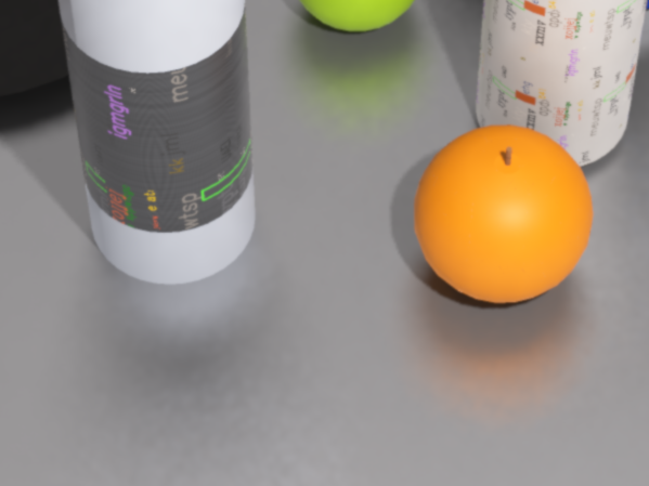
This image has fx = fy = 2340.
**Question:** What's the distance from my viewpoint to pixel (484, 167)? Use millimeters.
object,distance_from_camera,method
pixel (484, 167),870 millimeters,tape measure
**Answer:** 870

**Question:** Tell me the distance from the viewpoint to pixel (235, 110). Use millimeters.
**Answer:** 853

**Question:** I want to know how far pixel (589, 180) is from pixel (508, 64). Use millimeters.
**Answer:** 71

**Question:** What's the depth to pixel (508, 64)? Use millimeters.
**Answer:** 902

